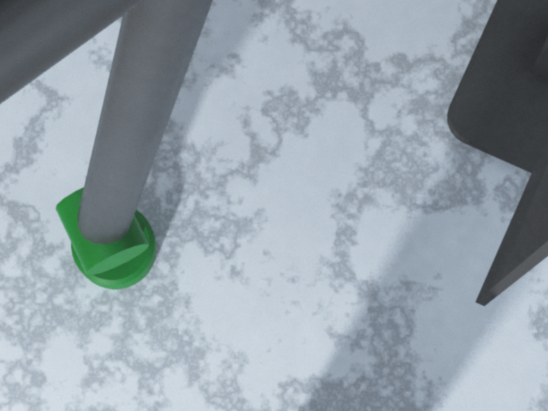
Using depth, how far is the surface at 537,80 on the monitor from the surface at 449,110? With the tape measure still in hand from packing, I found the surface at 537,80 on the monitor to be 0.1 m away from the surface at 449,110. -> 0.1 m
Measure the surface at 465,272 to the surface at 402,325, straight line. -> 0.09 m
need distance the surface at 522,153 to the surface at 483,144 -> 0.04 m
